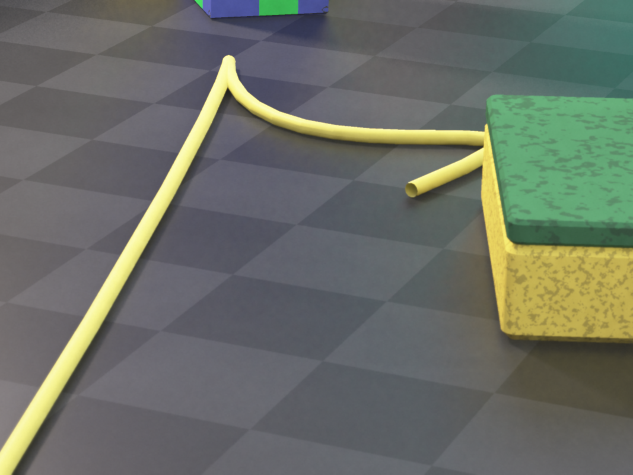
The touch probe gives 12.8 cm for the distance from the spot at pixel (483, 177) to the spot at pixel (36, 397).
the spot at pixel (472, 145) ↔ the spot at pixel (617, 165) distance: 8.4 cm
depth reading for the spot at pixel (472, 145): 50 cm
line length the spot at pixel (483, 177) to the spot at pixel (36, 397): 12.8 cm
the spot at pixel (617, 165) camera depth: 41.8 cm
